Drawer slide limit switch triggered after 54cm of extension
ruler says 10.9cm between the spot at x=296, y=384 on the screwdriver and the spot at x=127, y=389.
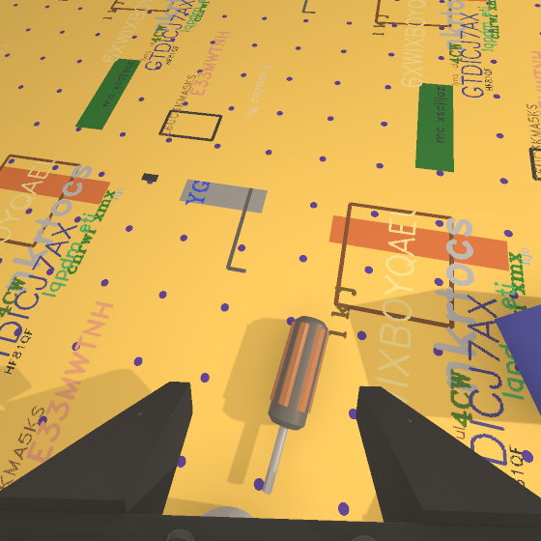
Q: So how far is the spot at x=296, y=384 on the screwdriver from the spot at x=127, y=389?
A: 10.9cm
